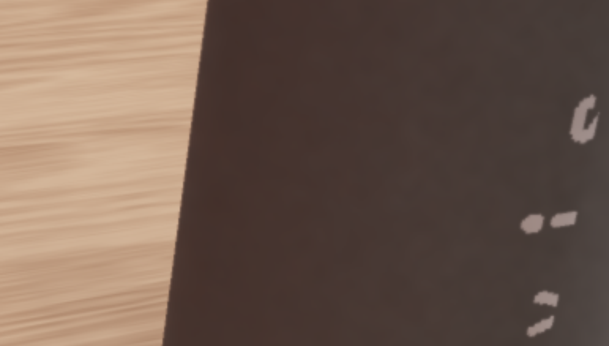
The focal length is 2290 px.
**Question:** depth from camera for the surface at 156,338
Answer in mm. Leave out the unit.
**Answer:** 374

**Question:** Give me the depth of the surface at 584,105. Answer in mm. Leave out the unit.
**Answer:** 292

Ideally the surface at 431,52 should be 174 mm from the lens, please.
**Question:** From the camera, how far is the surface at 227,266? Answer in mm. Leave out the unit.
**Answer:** 313

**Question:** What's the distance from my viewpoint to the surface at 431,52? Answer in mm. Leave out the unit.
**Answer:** 285

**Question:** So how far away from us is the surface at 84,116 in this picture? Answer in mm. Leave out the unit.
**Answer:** 439

